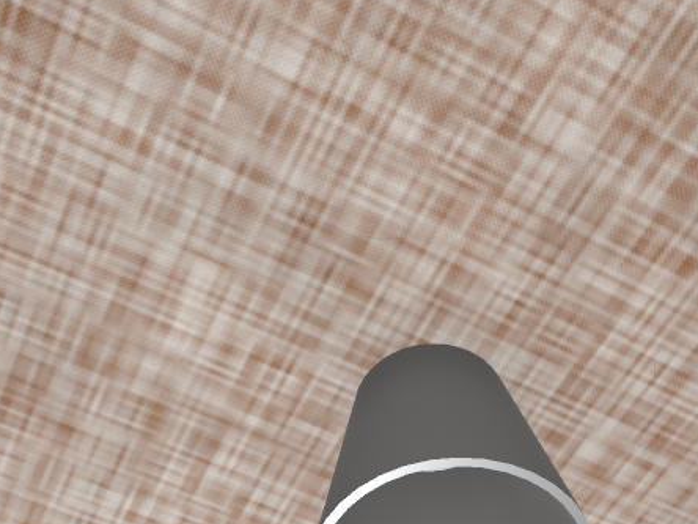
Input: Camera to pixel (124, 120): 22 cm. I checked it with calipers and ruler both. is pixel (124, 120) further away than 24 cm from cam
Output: no
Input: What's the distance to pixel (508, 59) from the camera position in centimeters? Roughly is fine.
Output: 21
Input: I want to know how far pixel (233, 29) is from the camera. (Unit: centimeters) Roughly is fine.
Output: 21
